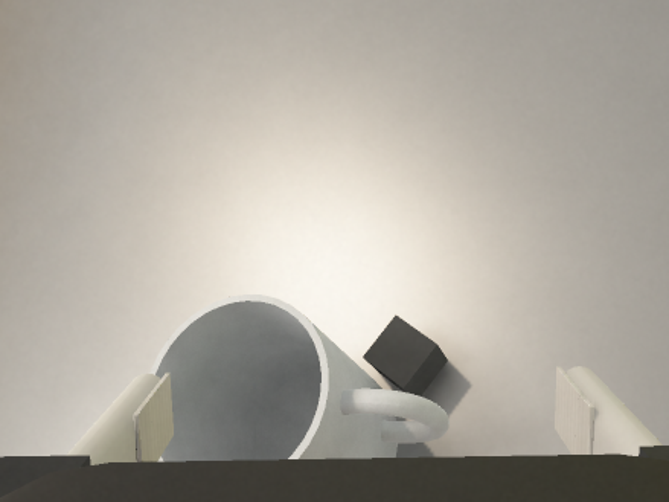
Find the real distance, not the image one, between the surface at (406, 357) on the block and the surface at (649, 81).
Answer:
Estimated: 21.6 cm.
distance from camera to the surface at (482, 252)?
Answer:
38.1 cm from the camera.
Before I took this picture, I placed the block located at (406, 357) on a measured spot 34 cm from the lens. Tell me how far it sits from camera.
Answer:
34 cm from the camera.
